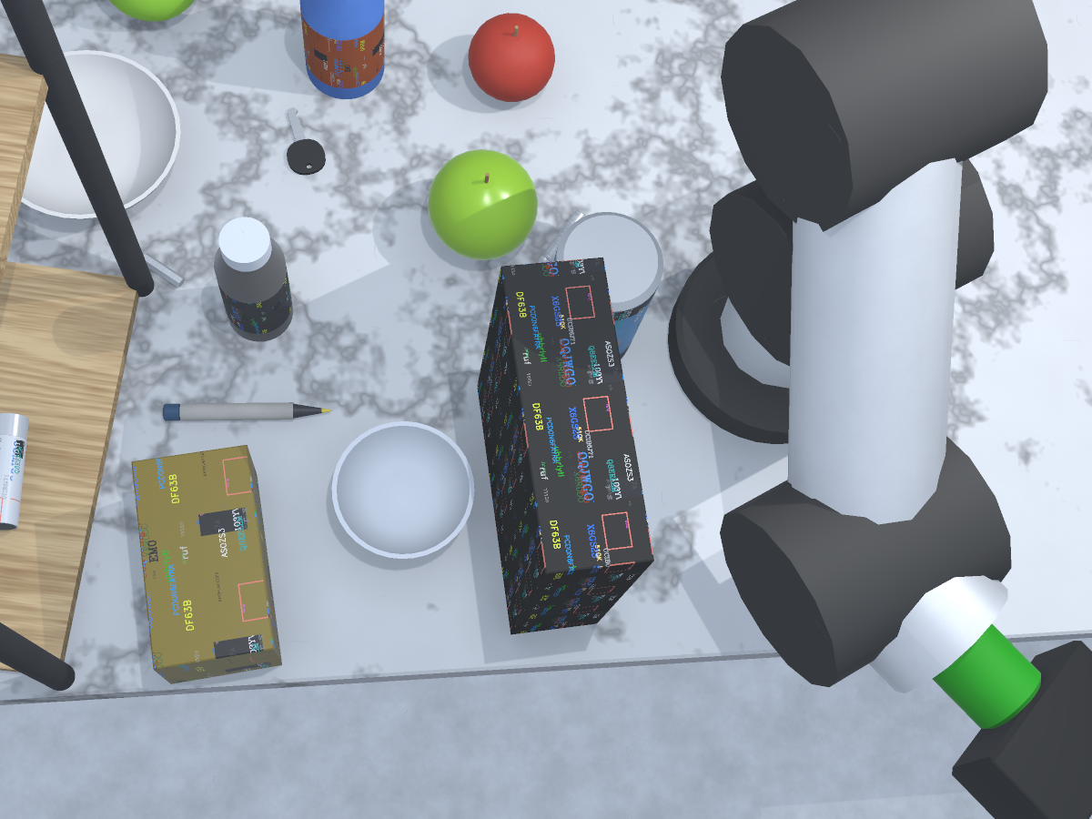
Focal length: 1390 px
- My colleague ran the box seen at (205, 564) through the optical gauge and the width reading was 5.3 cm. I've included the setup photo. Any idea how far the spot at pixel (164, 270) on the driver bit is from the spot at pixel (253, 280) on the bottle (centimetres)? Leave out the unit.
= 8.7
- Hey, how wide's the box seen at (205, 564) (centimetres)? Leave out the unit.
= 5.3
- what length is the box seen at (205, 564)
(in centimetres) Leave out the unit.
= 10
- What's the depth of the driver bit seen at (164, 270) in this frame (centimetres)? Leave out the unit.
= 69.7
